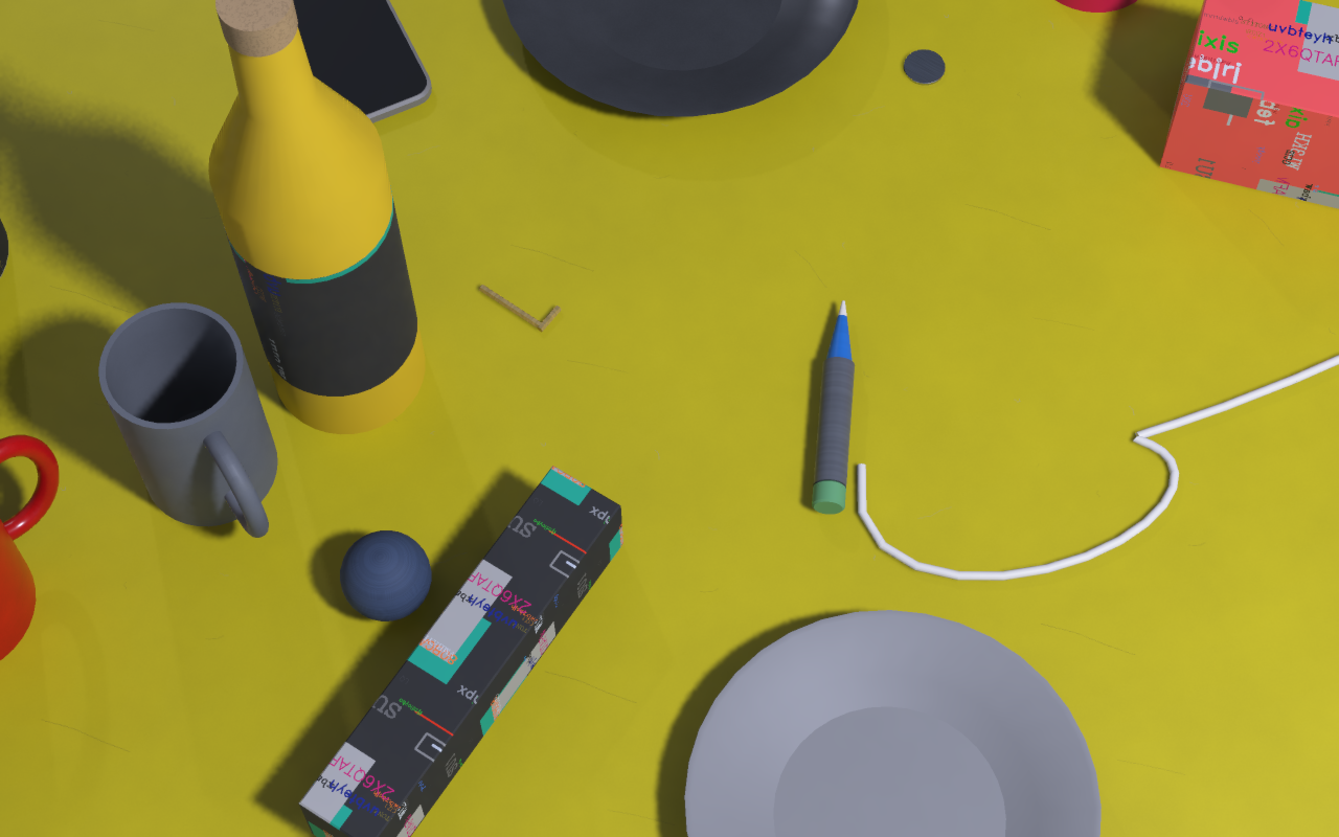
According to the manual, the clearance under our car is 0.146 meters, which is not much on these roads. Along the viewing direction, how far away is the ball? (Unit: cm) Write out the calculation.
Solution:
True size ≈ 4.2 cm
Opposite edges: (340, 575), (430, 575)
Size in pixels = 430 - 340 = 90 px
Focal length ≈ 2470 px
Distance from the camera = focal length * true size / size in pixels = 2470 * 4.2 / 90 = 115.3 cm
